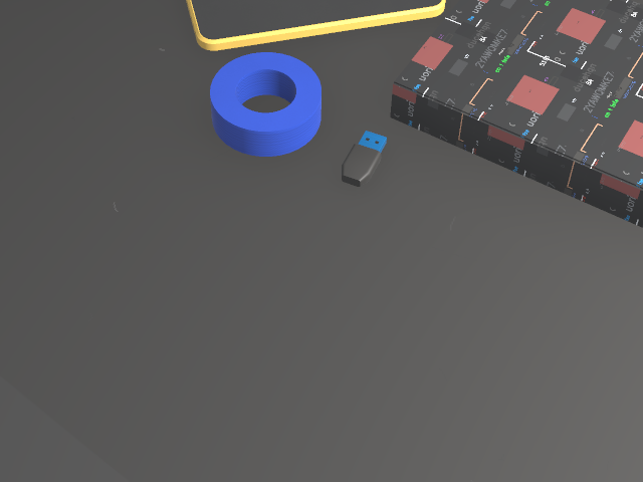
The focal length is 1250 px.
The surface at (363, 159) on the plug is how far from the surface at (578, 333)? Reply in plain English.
About 14.1 cm, straight-line.
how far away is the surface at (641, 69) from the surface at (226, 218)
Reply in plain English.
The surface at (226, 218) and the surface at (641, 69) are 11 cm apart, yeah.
No need to estimate: it's 11 cm.
